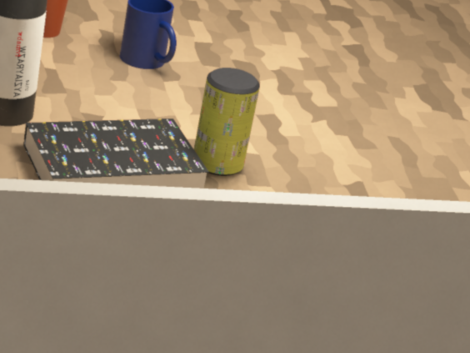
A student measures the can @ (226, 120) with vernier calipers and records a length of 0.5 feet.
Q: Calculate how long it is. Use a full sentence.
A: The overall length of the can @ (226, 120) works out to 0.5 feet.
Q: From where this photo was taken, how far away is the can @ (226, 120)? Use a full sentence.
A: The camera sees the can @ (226, 120) at a depth of 6.2 feet.
